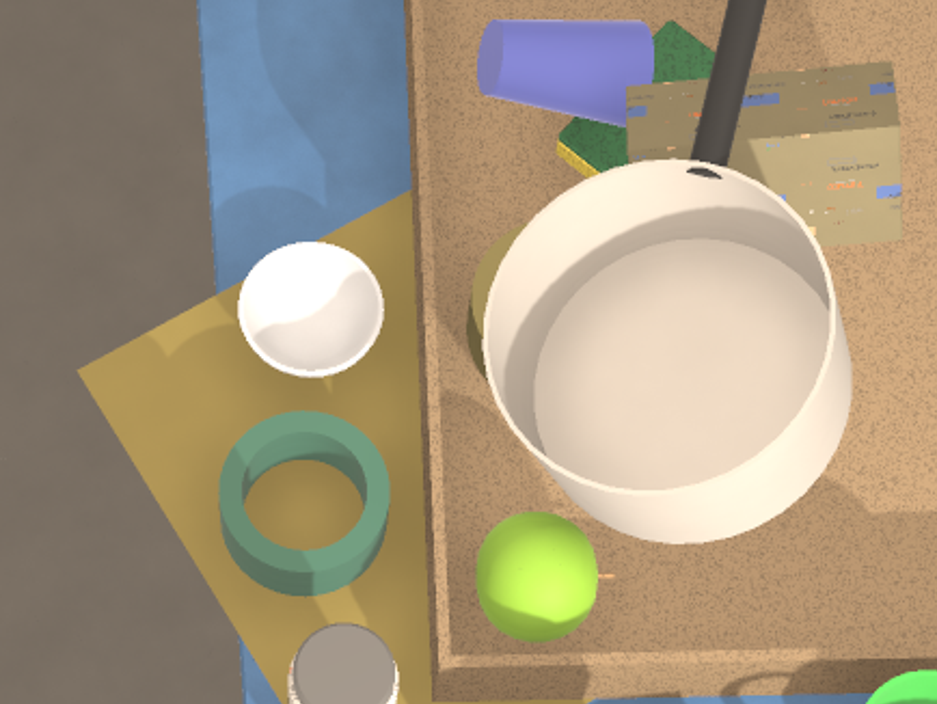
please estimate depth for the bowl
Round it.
Approximately 1.8 m.
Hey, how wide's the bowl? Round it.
Approximately 0.1 m.
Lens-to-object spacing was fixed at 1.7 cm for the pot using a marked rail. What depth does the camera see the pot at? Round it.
1.7 cm can't be right. It looks like about 1.7 m.
